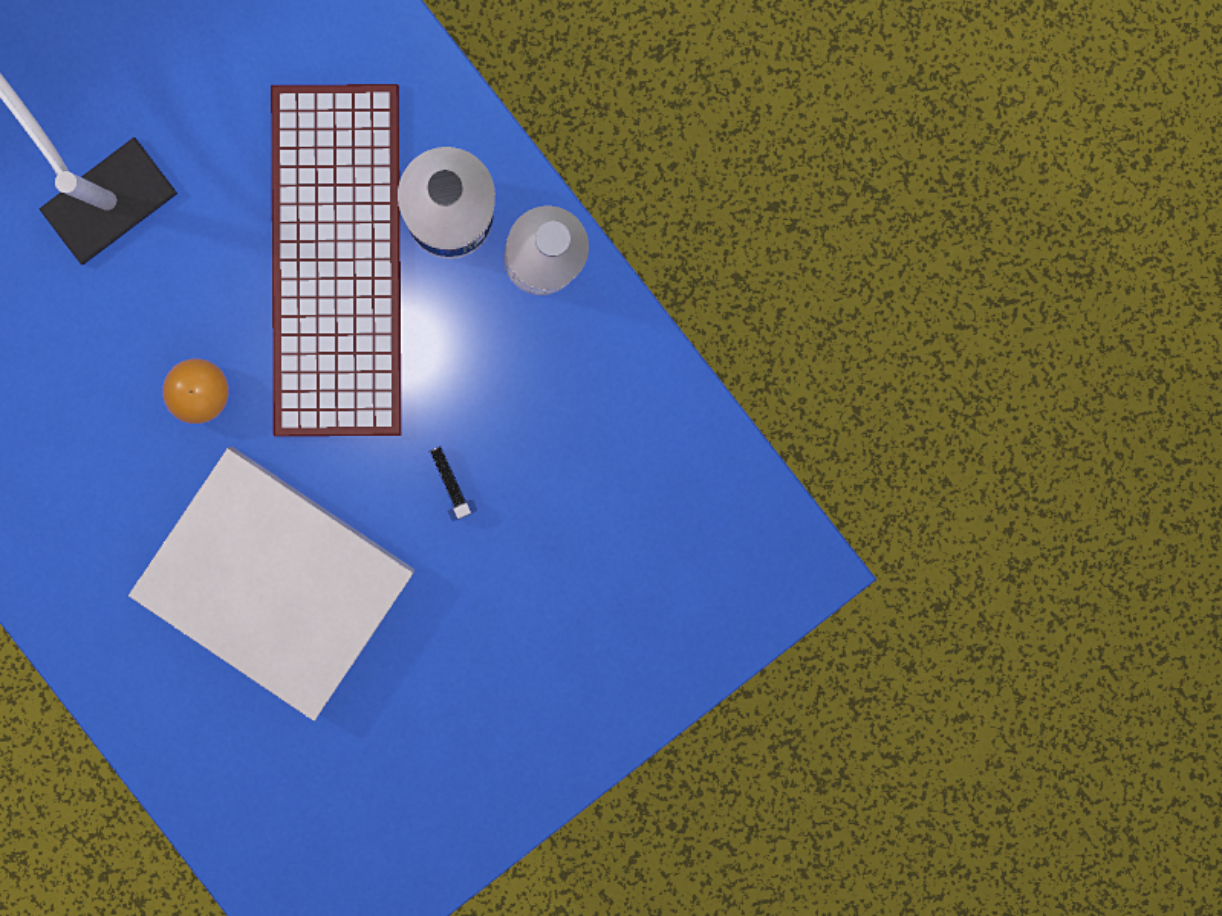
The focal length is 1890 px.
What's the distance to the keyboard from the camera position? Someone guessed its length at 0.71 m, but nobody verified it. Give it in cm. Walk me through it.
True size ≈ 35.6 cm
Edge pixels: (334, 84), (337, 434)
Size in the image = √((337 - 334)² + (434 - 84)²) = 350 px
Distance = focal length · true size / size in the image = 1890 · 35.6 / 350 = 192.2 cm
